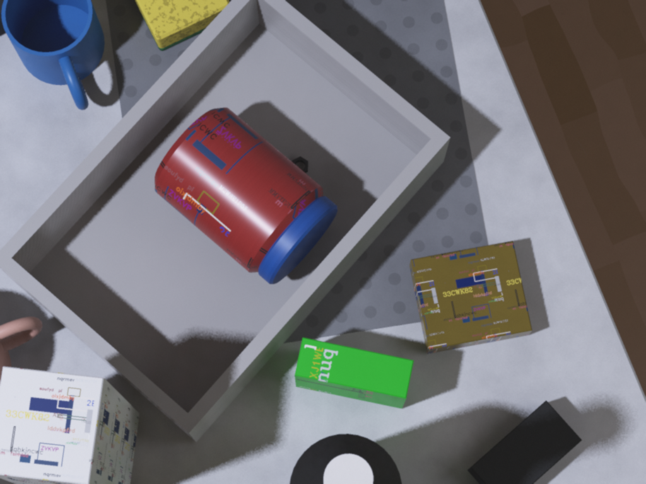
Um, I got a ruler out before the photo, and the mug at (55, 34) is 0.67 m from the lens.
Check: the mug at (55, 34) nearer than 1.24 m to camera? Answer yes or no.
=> Yes
